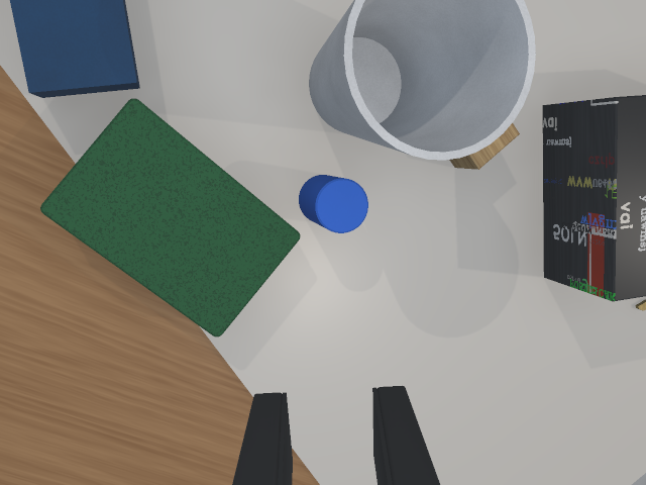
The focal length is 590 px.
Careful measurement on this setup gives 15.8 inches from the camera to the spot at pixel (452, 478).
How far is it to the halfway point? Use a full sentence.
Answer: Going by the figure you gave, it's 7.9 inches.
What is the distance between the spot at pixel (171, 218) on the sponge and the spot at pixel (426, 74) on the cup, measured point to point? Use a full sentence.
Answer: As the crow flies, the spot at pixel (171, 218) on the sponge to the spot at pixel (426, 74) on the cup is 6.1 inches.
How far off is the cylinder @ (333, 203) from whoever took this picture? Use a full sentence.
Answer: In camera coordinates, the cylinder @ (333, 203) has a depth of 12 inches.
